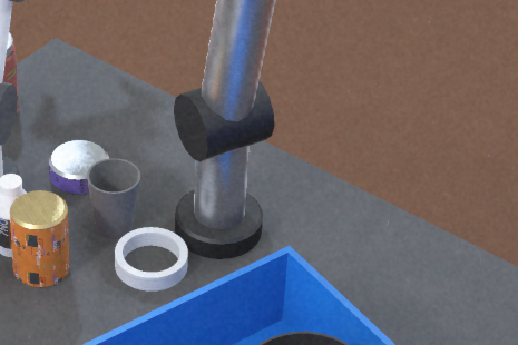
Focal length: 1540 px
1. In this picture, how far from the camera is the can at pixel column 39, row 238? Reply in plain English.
The can at pixel column 39, row 238 is at a depth of 195 cm.
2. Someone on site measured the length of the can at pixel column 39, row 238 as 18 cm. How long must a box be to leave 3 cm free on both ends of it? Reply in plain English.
That would be 24 cm.
